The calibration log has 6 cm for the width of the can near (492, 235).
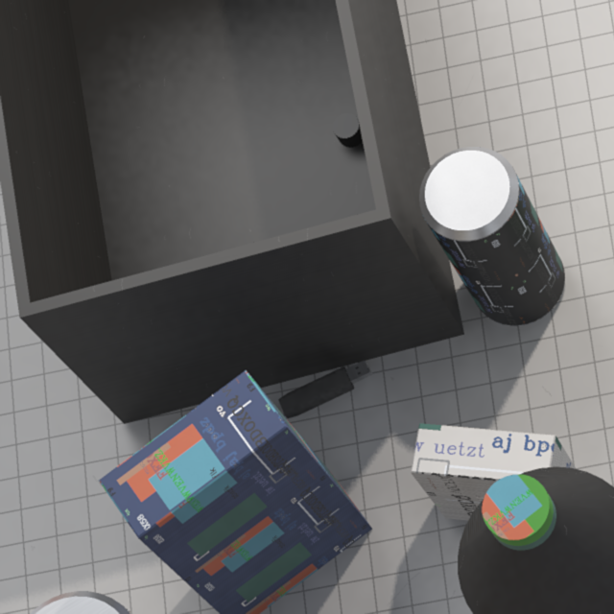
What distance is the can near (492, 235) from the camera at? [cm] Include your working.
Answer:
Real size = 6.0 cm, as given
Endpoints: (450, 259), (537, 213)
Size in pixels = sqrt((537 - 450)^2 + (259 - 213)^2) = 98 px
Focal length ≈ 3190 px
Depth = focal length * real size / size in pixels = 3190 * 6.0 / 98 = 195.3 cm
